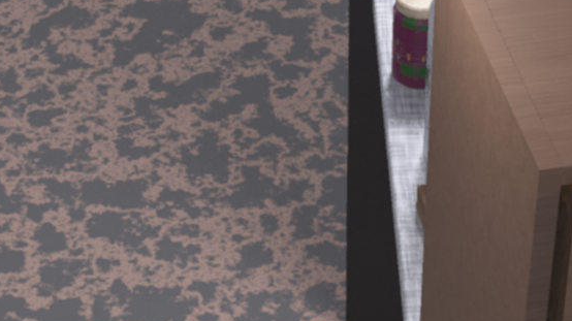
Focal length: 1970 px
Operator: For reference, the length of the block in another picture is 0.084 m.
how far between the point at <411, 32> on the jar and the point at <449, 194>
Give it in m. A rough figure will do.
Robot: 0.6 m.
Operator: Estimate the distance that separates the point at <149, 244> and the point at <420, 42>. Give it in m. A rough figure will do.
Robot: 1.3 m.
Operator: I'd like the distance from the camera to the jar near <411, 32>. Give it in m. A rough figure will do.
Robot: 2.2 m.
